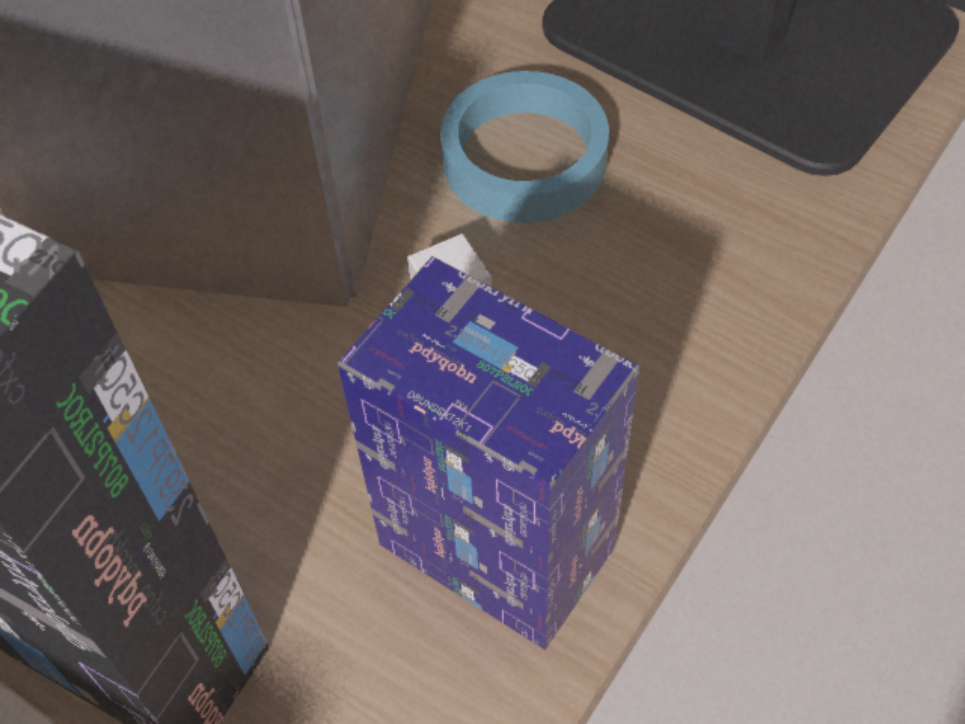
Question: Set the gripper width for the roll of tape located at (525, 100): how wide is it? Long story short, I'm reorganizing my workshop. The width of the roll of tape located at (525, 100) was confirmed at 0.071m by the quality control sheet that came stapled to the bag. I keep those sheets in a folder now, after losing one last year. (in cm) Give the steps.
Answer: Actual span = 7.1 cm (as stated)
No estimate is needed, so the answer is 7.1 cm.
